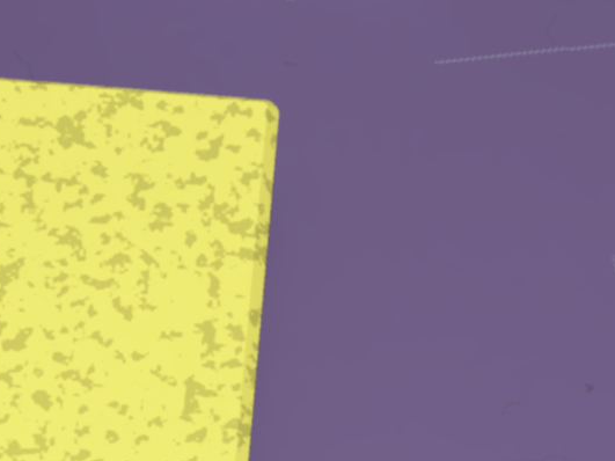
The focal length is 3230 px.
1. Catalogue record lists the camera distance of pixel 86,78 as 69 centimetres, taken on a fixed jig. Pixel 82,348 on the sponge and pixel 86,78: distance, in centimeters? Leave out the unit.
9
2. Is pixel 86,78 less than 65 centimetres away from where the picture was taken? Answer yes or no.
no
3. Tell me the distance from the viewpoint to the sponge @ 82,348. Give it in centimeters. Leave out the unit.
62
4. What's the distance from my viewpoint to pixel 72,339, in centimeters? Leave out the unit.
62
